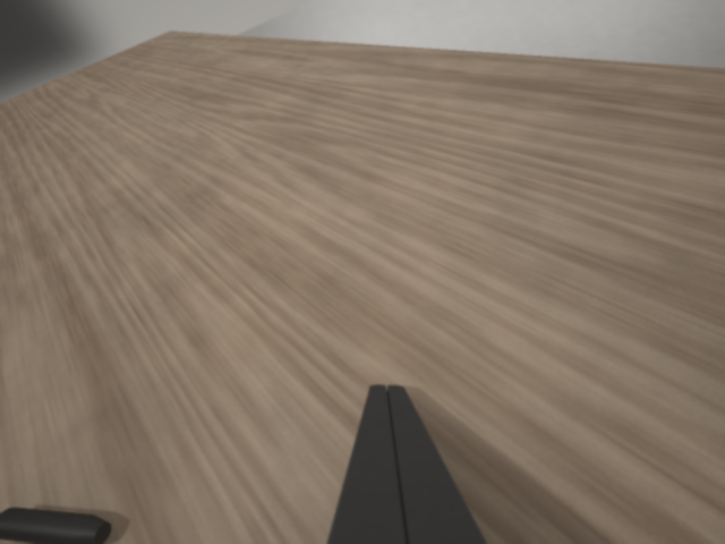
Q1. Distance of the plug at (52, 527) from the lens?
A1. 0.114 m

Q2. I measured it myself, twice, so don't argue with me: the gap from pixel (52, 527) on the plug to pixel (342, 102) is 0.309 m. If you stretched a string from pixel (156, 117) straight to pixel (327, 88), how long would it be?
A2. 0.2 m

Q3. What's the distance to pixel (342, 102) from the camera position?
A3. 0.311 m

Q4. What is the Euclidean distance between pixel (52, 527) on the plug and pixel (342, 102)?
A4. 0.309 m

